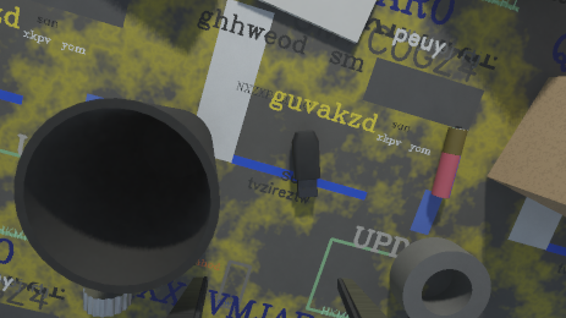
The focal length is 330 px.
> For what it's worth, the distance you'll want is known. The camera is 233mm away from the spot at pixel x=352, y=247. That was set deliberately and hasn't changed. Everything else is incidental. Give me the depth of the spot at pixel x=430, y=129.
The depth is 222mm.
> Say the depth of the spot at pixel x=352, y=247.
The stated value is 233mm.
